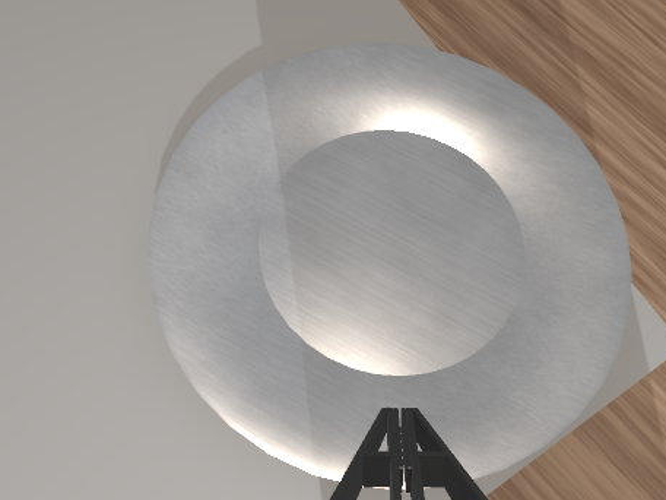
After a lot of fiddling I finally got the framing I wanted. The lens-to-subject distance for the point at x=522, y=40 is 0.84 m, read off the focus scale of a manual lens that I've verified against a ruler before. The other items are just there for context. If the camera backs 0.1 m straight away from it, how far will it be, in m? 0.94 m
